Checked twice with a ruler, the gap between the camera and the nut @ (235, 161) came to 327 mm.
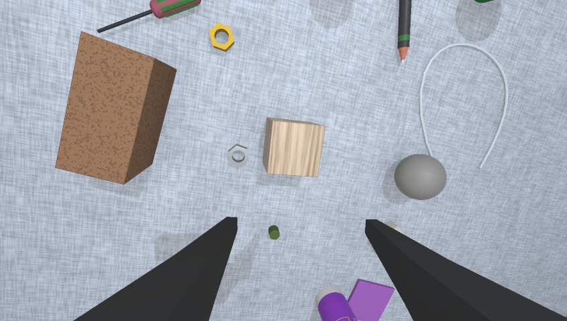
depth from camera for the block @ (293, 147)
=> 284 mm
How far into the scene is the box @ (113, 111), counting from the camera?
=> 224 mm
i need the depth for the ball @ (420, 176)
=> 327 mm
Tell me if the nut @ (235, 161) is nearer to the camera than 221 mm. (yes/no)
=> no
